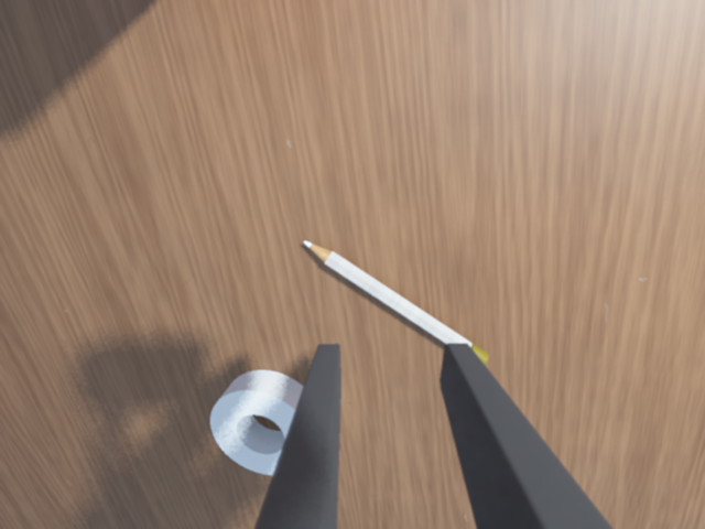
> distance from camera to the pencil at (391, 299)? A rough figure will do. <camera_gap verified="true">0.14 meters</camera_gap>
0.14 meters
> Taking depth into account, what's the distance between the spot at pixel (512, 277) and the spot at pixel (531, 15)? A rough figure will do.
About 0.09 meters
